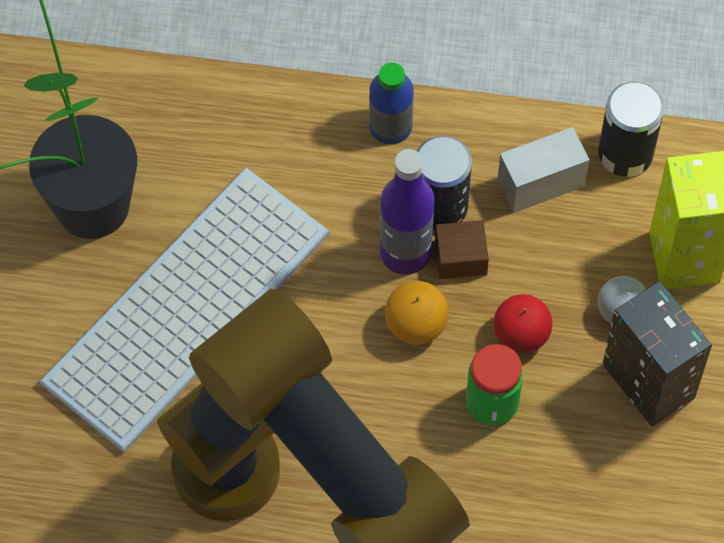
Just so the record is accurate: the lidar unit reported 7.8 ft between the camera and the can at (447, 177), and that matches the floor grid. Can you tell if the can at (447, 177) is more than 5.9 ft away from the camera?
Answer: yes
